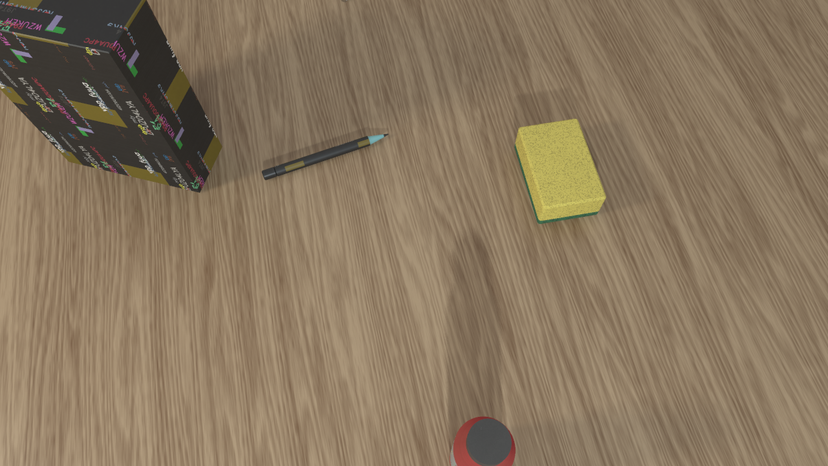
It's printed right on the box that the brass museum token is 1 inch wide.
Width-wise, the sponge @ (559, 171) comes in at 2.7 inches.
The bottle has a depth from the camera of 16.2 inches.
